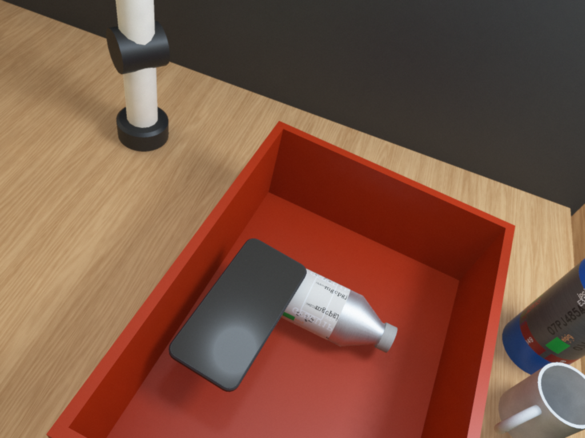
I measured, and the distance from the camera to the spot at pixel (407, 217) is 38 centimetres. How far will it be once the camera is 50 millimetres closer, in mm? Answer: 330
